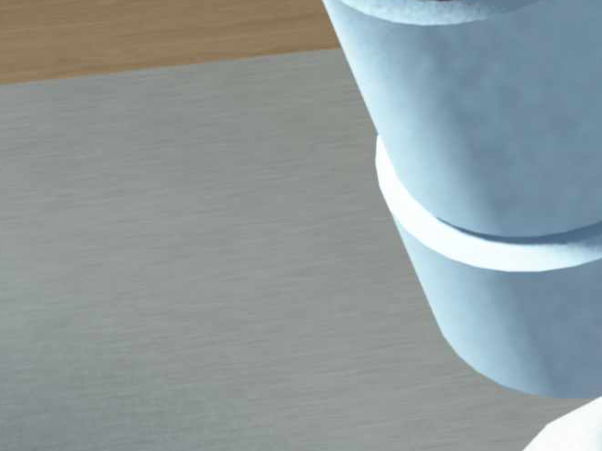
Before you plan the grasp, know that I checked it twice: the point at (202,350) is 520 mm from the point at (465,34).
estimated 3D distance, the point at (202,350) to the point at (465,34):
520 mm
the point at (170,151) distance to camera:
1273 mm
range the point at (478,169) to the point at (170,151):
574 mm
